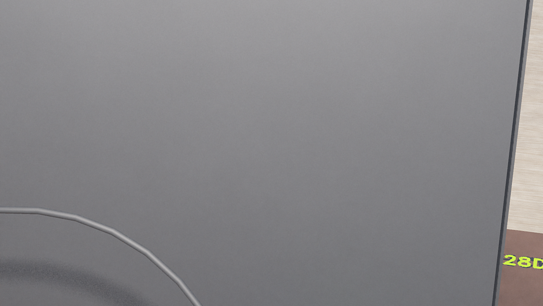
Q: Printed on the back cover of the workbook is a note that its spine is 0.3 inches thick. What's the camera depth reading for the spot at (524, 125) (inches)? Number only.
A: 123.1
